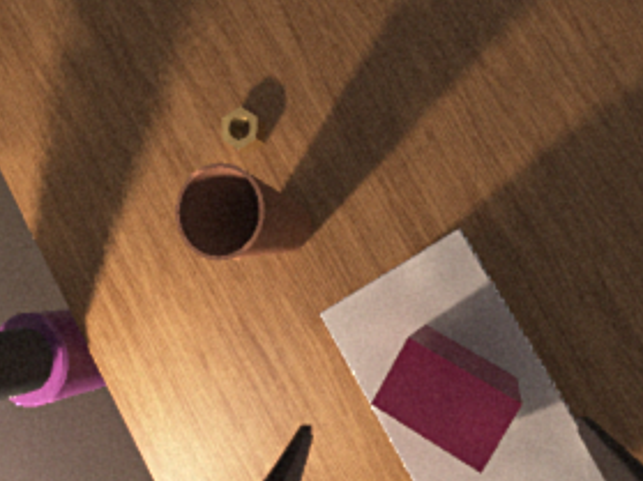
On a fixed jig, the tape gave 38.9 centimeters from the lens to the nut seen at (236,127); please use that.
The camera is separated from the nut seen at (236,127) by 38.9 centimeters.
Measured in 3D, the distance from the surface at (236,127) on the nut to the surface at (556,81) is 23.6 centimeters.
